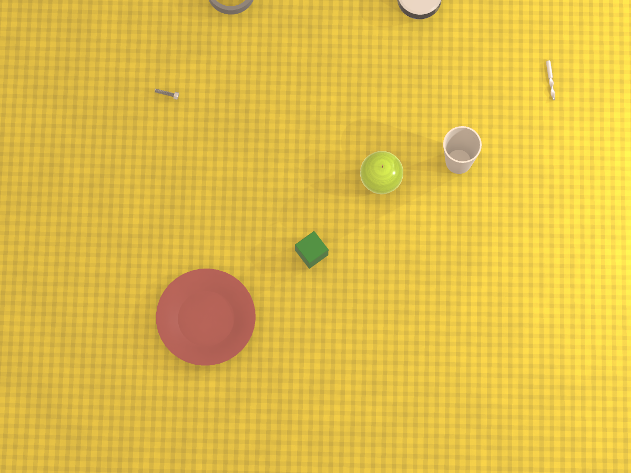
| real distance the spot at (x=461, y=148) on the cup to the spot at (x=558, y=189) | 0.2 metres |
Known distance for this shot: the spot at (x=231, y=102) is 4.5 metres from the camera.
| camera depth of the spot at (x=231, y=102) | 4.5 metres |
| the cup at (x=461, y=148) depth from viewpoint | 4.5 metres |
